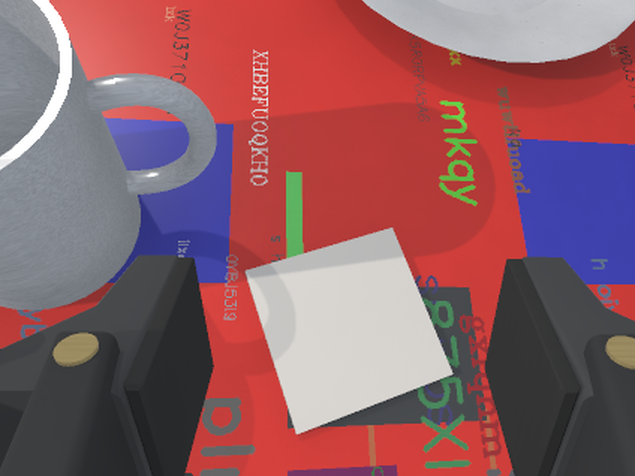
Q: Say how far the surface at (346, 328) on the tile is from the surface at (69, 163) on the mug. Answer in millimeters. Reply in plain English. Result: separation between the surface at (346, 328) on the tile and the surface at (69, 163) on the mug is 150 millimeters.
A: A string stretched from the surface at (346, 328) on the tile to the surface at (69, 163) on the mug would measure 150 millimeters.
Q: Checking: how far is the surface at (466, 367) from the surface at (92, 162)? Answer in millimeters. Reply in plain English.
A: The distance from the surface at (466, 367) to the surface at (92, 162) is 201 millimeters.
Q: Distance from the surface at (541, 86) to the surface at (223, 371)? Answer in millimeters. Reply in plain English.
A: In the real scene, the surface at (223, 371) and the surface at (541, 86) are separated by 269 millimeters, point to point.
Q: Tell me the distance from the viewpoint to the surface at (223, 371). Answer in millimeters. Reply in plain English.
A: Along the camera's viewing axis, the surface at (223, 371) is 265 millimeters out.
